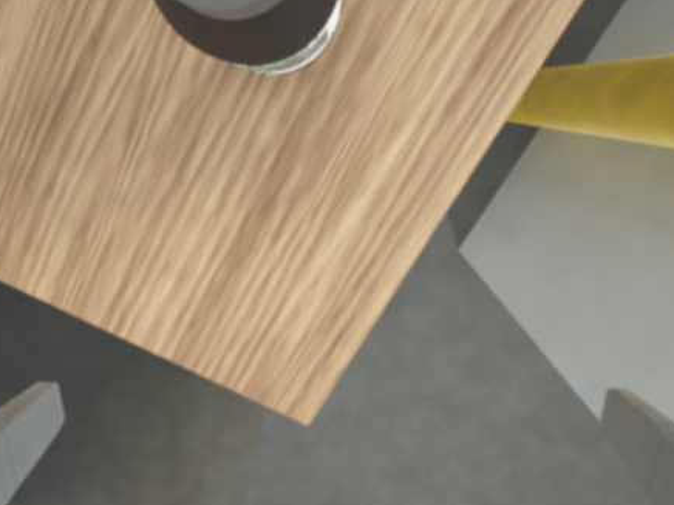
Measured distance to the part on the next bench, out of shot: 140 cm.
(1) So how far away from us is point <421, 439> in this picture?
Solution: 124.2 cm
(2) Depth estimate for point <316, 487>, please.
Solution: 127.8 cm
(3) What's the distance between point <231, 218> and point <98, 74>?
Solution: 6.8 cm
